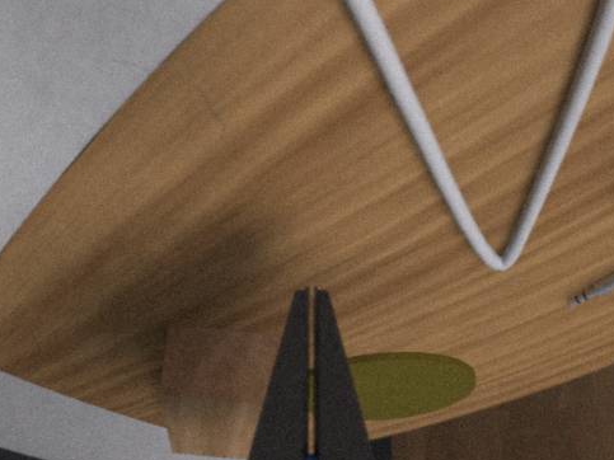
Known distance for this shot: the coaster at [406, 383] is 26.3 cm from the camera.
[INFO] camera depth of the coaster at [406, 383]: 26.3 cm
